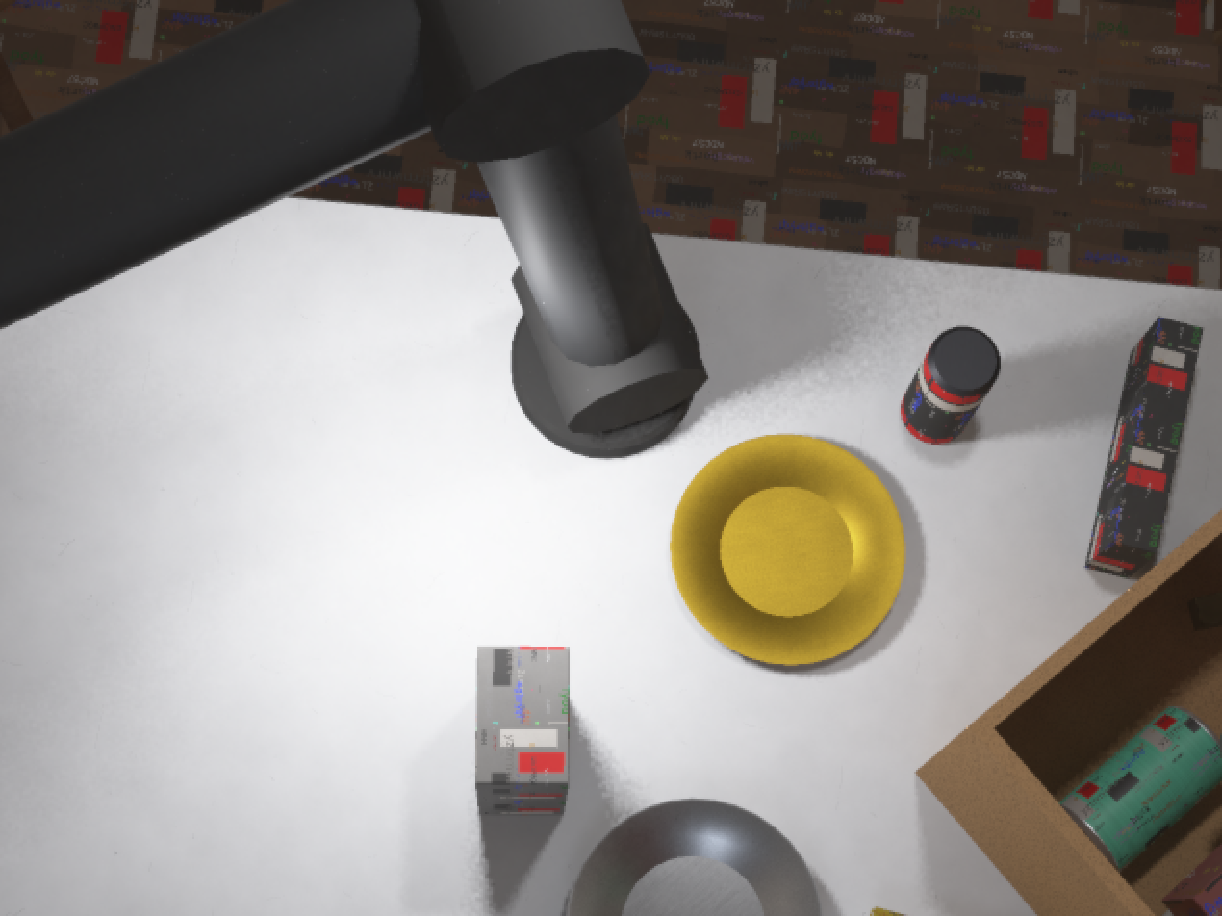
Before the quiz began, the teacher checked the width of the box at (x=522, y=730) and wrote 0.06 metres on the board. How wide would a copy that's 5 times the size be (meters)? That comes to 0.3 metres.
